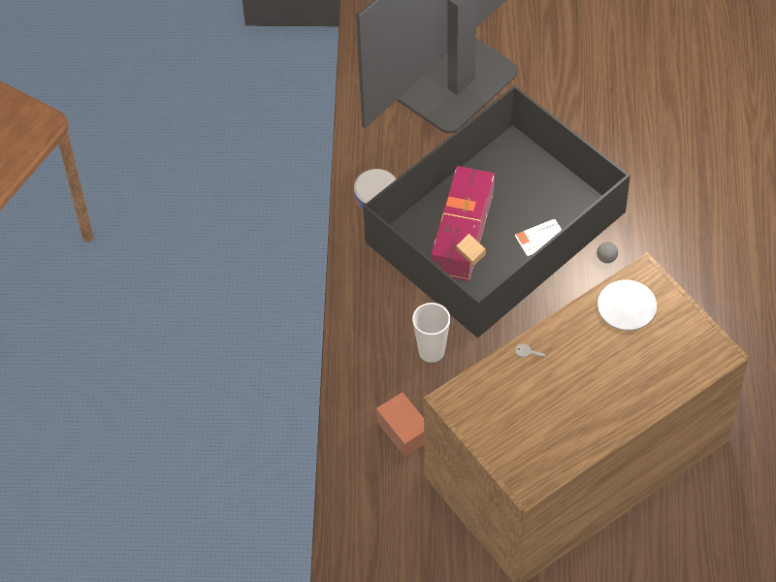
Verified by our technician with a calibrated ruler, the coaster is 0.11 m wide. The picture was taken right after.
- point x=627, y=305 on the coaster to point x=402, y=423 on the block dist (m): 0.52
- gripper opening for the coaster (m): 0.11
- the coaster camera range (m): 4.02
